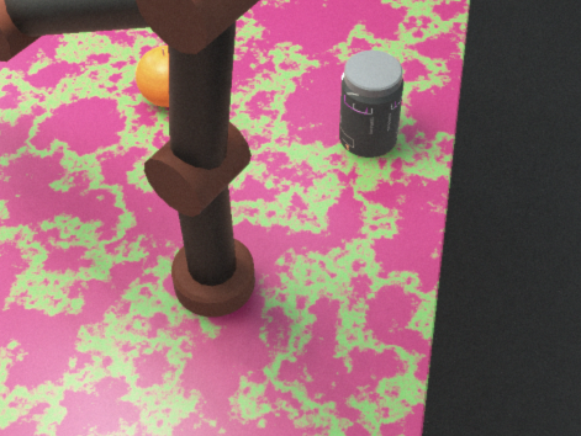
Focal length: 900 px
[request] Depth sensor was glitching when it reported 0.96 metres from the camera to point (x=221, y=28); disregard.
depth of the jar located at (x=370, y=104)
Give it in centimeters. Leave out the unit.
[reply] 98.2
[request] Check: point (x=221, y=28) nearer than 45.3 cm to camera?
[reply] no
